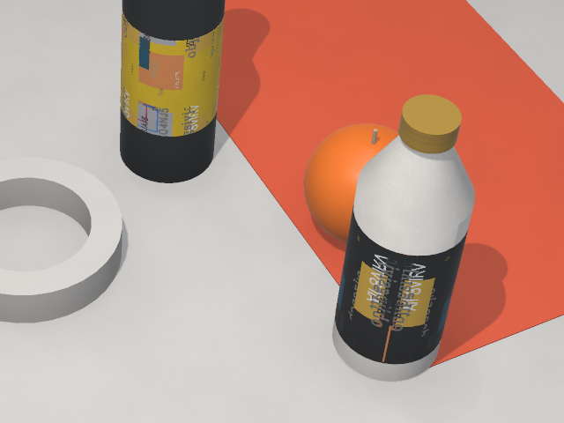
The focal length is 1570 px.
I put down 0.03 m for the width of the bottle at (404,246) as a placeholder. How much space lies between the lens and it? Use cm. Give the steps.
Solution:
True span: about 6.1 cm
Opposite edges: (350, 224), (462, 250)
Span in the image = sqrt((462 - 350)^2 + (250 - 224)^2) = 115 px
Depth = focal length * true span / span in the image = 1570 * 6.1 / 115 = 83.3 cm
